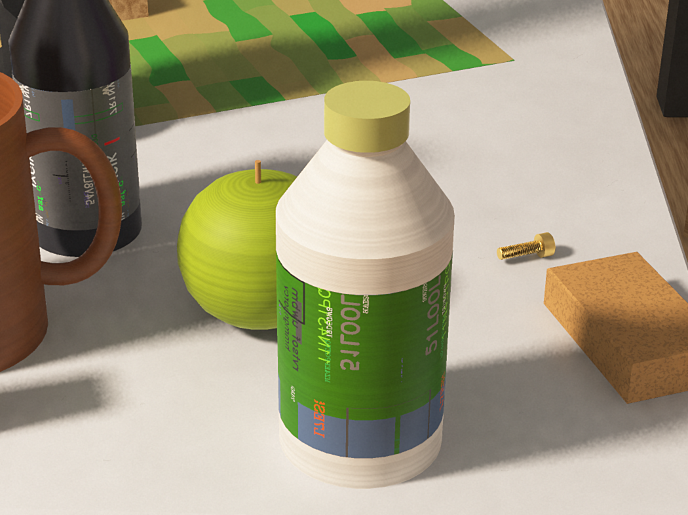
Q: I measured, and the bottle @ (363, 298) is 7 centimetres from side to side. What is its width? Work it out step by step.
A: Real span ≈ 7.0 cm (your figure)
Answer: 7.0 cm
